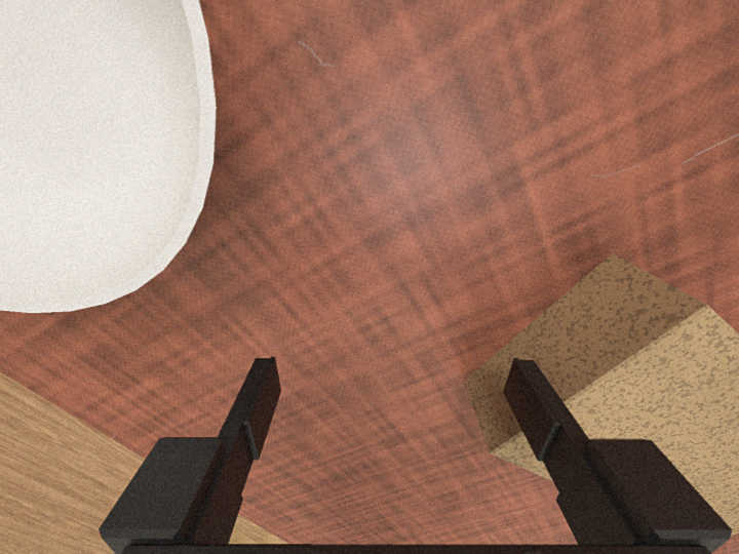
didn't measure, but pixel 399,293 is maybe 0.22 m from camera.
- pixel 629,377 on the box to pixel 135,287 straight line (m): 0.15
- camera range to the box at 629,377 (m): 0.093
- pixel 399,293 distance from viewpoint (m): 0.12
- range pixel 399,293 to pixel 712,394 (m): 0.109
